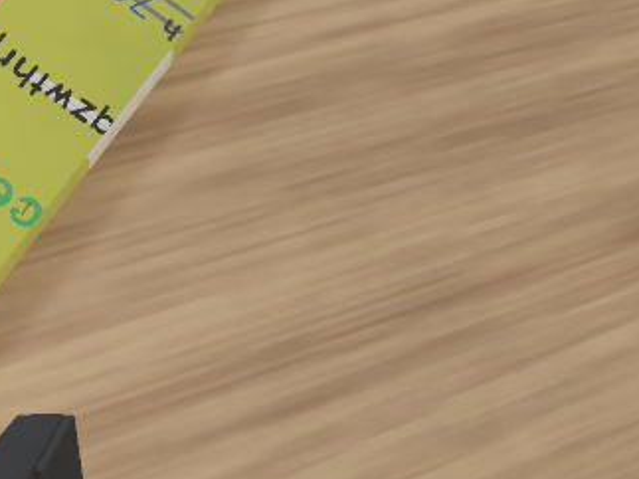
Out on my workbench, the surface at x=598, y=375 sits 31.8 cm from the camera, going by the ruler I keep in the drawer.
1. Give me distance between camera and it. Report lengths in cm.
You said it's 31.8cm.
